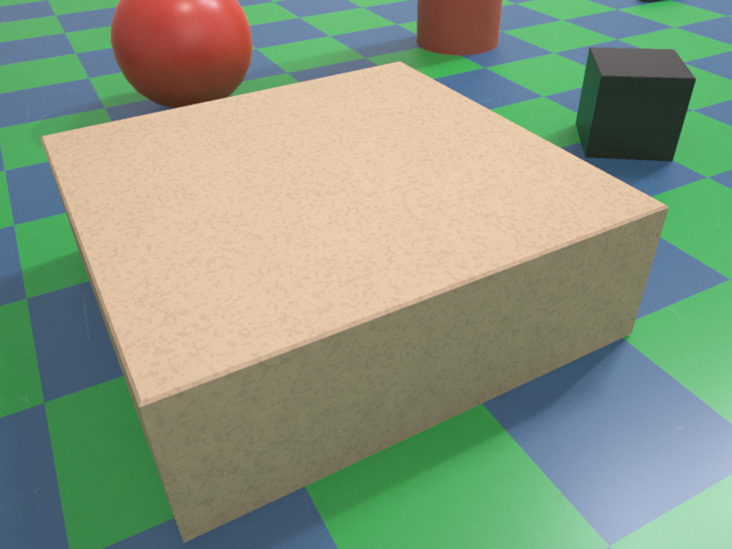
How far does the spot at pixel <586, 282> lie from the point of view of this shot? 19.2 cm
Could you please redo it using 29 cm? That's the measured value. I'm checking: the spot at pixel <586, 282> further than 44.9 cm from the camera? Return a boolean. false
